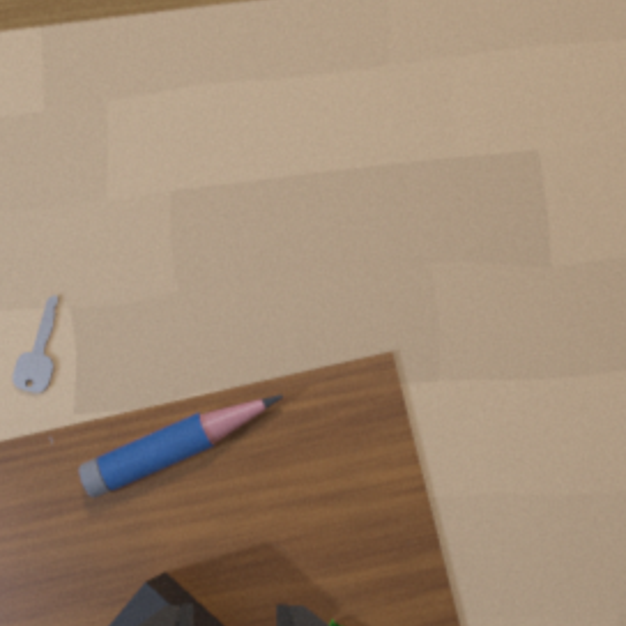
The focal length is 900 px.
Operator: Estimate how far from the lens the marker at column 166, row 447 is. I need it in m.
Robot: ~0.401 metres
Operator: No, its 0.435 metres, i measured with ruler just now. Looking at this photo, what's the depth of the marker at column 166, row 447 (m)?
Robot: 0.435 metres
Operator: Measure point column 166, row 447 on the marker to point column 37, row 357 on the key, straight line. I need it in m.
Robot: ~0.089 metres
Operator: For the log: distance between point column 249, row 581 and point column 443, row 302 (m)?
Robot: ~0.169 metres
